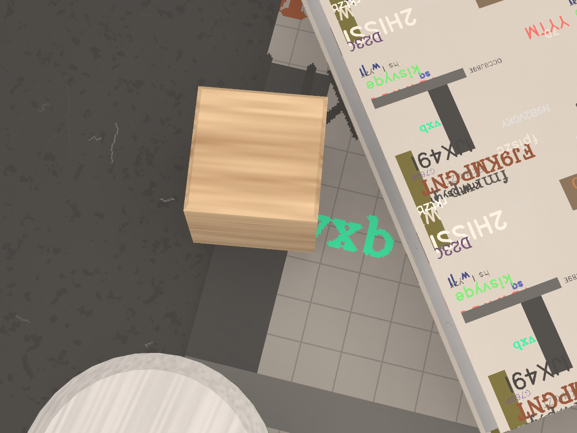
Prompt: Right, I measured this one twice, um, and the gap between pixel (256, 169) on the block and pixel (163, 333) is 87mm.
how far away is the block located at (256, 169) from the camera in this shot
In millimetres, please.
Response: 417mm.

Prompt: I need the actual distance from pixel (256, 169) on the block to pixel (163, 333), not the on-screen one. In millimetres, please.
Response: 87mm.

